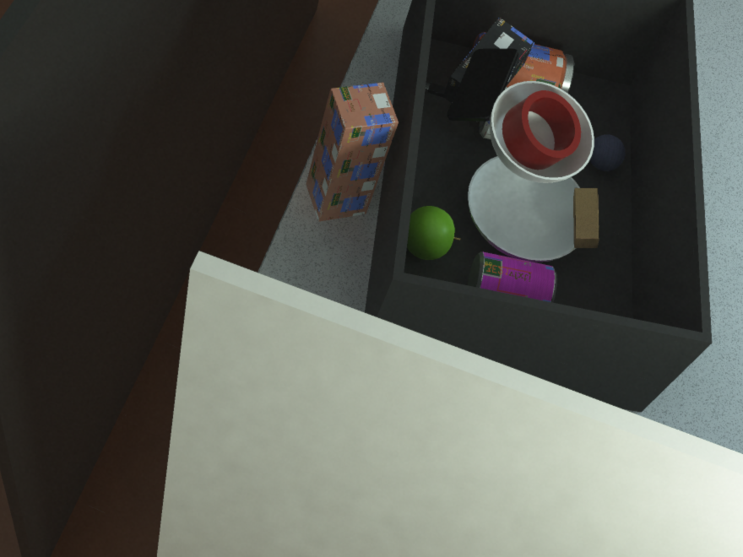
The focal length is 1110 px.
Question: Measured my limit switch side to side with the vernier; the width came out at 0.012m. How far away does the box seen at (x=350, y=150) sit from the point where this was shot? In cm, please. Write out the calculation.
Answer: Real size ≈ 9.3 cm
Edge pixels: (317, 143), (384, 160)
Size in the image = √((384 - 317)² + (160 - 143)²) = 69 px
Distance = focal length · real size / size in the image = 1110 · 9.3 / 69 = 149.6 cm
